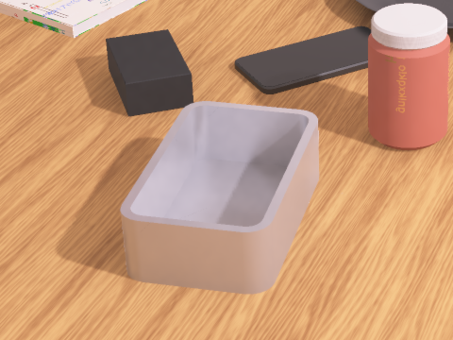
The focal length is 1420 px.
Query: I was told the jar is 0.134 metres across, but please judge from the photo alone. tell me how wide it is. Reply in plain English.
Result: The physical width of the jar comes out to 0.068 metres.
